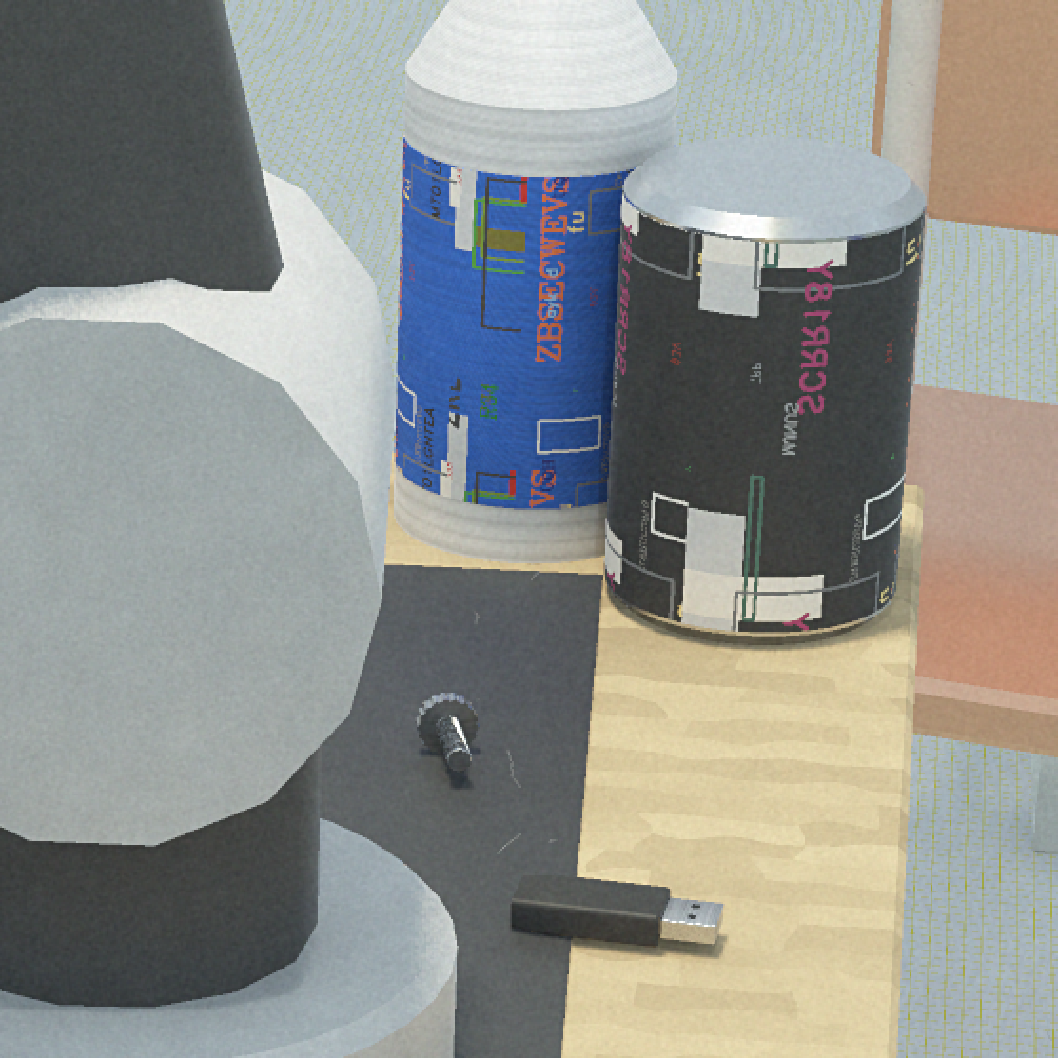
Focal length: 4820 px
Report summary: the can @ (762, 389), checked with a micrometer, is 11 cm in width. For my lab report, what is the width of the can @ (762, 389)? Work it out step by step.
True size ≈ 11.0 cm (from the question)
Answer: 11.0 cm
